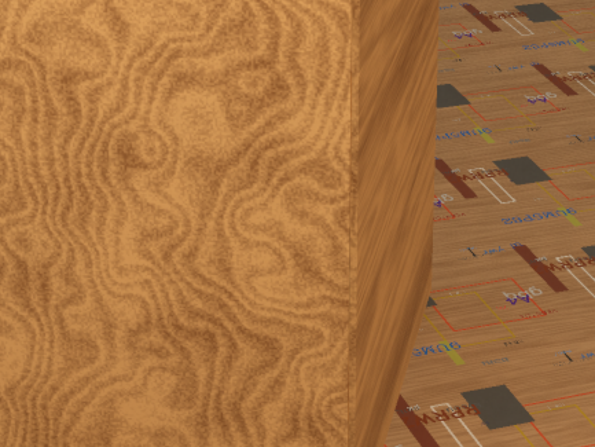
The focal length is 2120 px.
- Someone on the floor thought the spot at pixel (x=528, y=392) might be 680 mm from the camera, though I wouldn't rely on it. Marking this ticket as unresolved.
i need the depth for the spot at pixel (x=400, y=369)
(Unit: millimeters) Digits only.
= 1270
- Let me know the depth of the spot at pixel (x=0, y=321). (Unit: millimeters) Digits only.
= 1113
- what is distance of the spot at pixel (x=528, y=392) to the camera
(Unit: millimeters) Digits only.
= 1275
